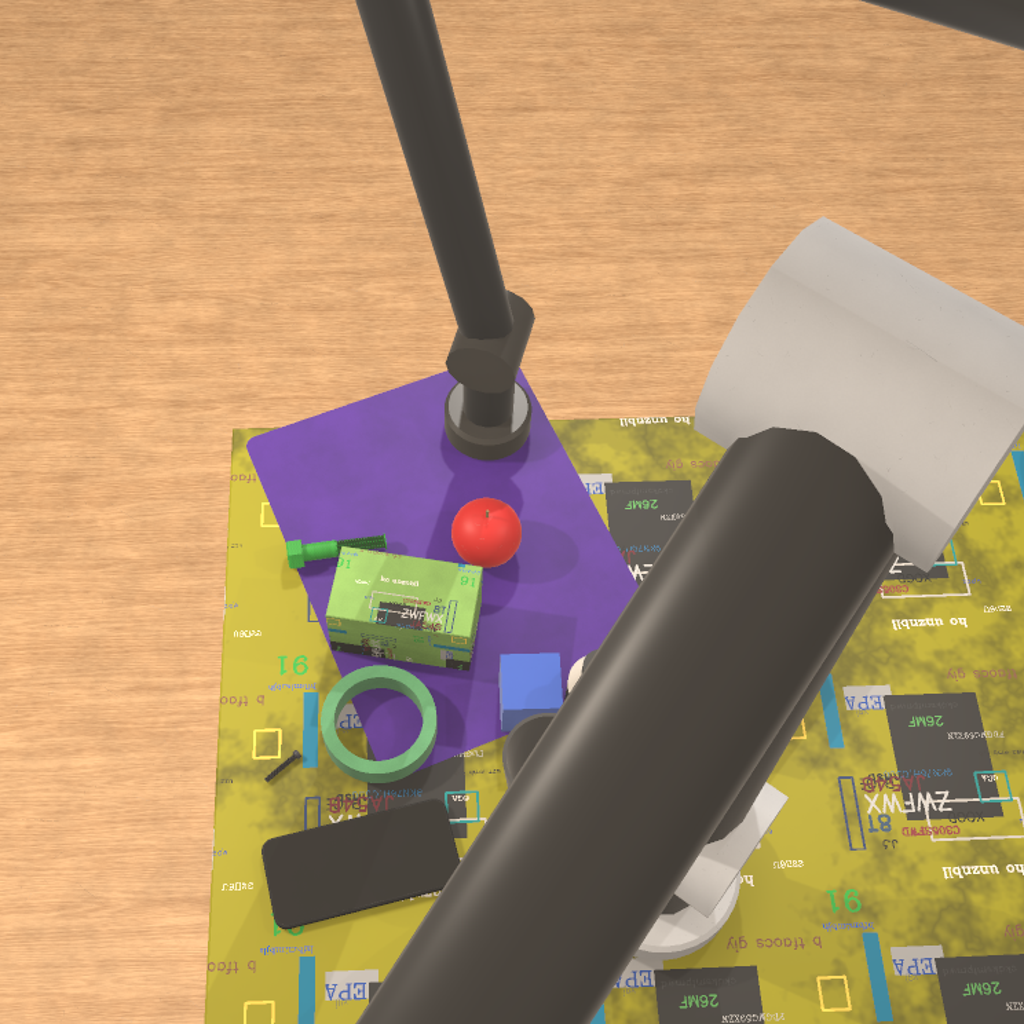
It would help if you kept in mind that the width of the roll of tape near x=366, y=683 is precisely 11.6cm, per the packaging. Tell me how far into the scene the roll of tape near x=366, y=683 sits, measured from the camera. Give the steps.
Physical size = 11.6 cm (given)
Endpoints: (321, 723), (435, 723)
Size in the image = 435 - 321 = 114 px
Focal length ≈ 1420 px
Distance = focal length × physical size / size in the image = 1420 × 11.6 / 114 = 144.5 cm
